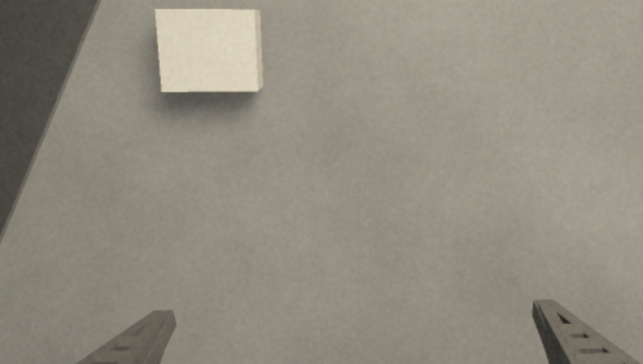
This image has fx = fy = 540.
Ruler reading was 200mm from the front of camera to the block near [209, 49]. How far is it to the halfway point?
100mm

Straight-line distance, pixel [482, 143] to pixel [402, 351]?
Around 103mm

